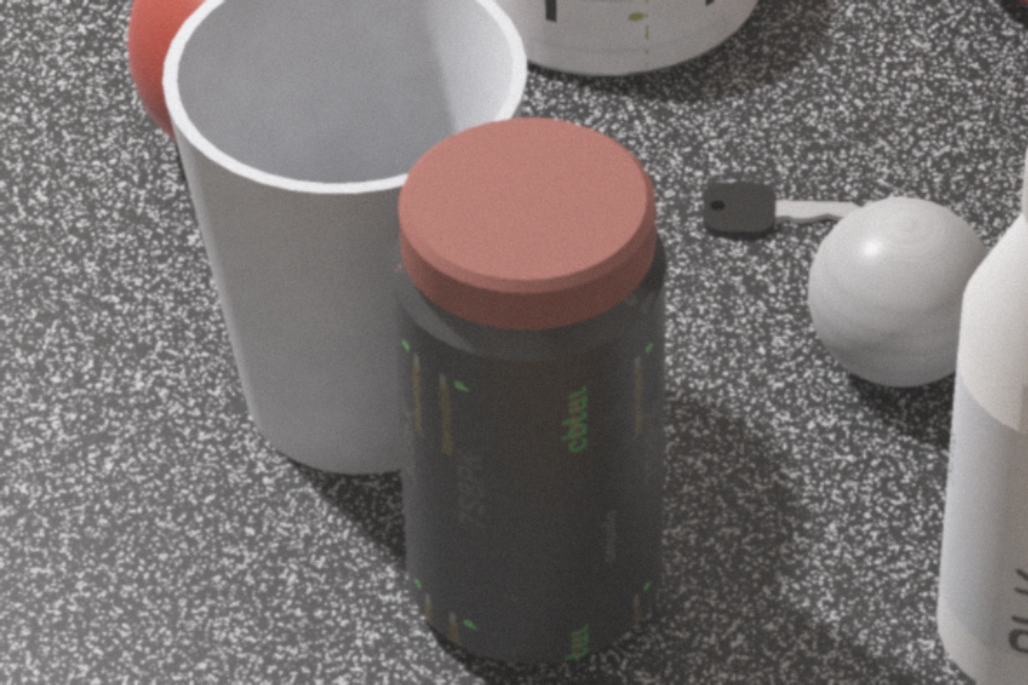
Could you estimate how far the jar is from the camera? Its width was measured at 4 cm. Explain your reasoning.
Real span = 4.0 cm (your figure)
Endpoints: (397, 390), (664, 390)
Span in the image = 664 − 397 = 267 px
Focal length ≈ 4100 px
Distance = focal length × real span / span in the image = 4100 × 4.0 / 267 = 61.4 cm
